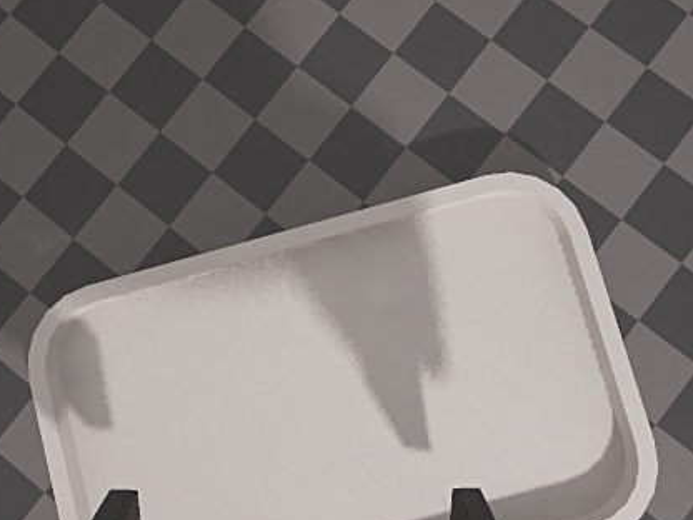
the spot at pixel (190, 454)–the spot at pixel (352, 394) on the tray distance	5.2 centimetres
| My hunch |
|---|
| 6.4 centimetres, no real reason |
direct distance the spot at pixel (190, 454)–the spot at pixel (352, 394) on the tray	5.2 centimetres
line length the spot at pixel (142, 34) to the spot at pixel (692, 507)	22.4 centimetres
